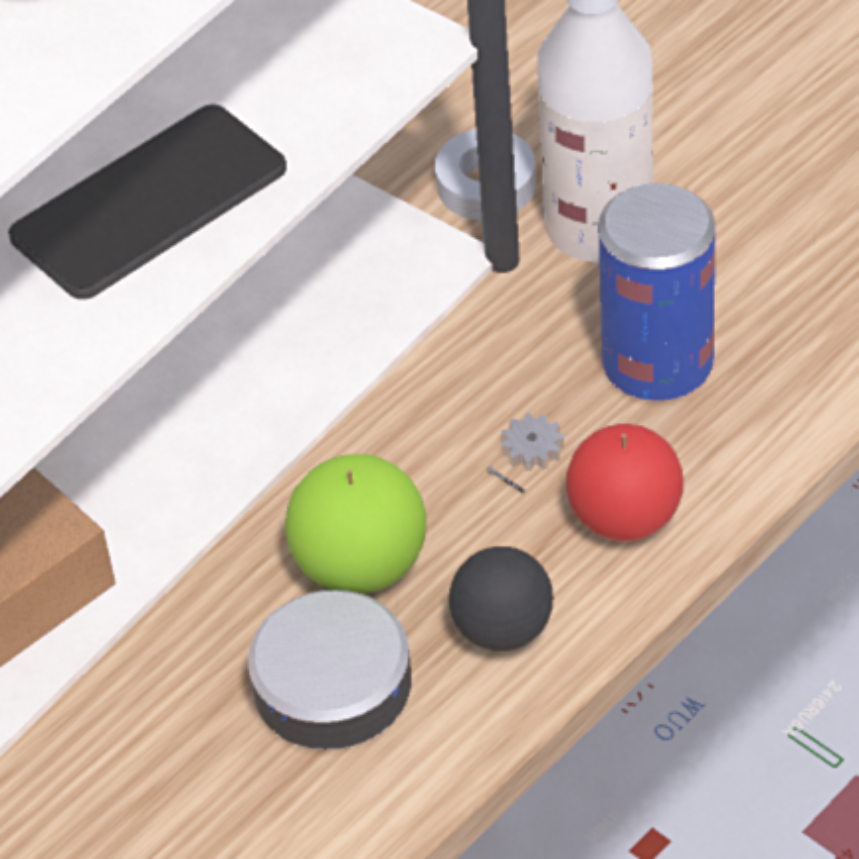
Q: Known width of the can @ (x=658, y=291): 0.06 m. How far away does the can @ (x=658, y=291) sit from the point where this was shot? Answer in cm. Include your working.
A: True span = 6.0 cm (from the question)
Edge pixels: (600, 292), (713, 292)
Span in the image = 713 − 600 = 113 px
Focal length ≈ 3000 px
Distance = focal length × true span ÷ span in the image = 3000 × 6.0 ÷ 113 = 159.3 cm
